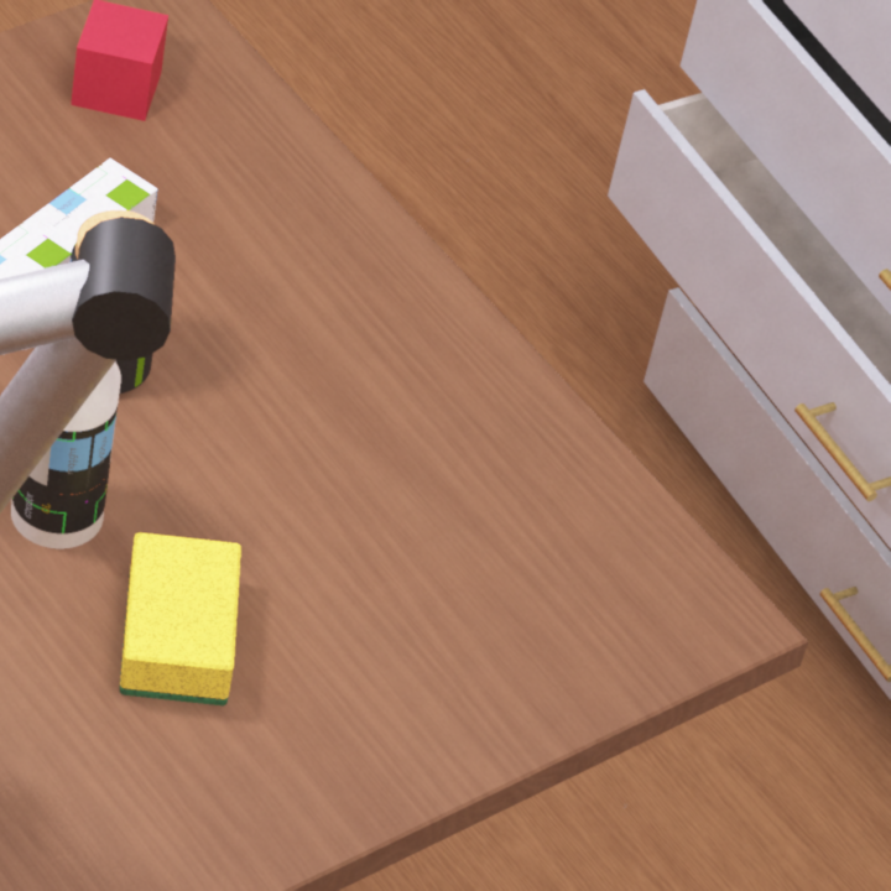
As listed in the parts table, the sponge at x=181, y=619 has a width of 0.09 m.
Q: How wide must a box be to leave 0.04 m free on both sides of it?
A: 0.17 m
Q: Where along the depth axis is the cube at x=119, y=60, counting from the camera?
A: about 3.51 m
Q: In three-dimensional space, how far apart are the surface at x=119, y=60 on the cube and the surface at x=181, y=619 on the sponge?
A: about 0.67 m
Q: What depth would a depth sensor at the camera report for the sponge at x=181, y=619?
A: about 3.07 m
